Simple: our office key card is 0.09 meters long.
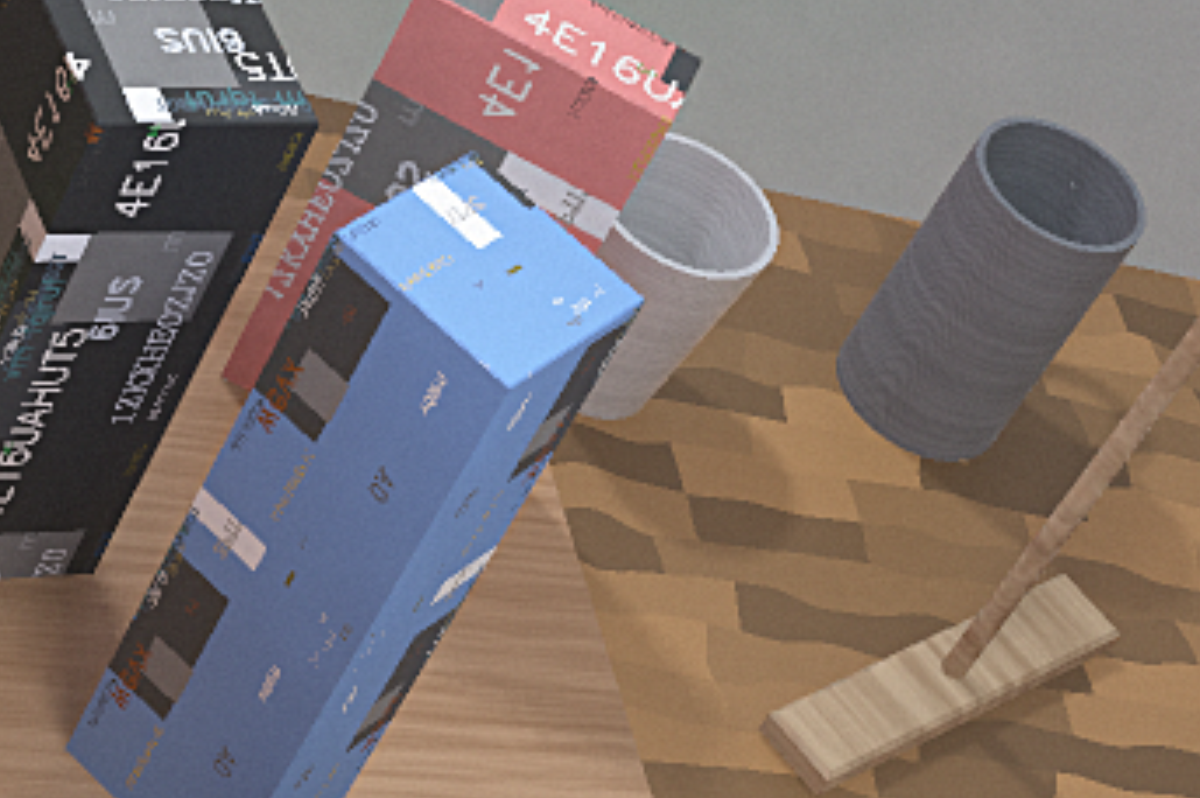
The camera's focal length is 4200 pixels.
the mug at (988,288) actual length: 0.13 meters
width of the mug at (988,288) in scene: 0.06 meters
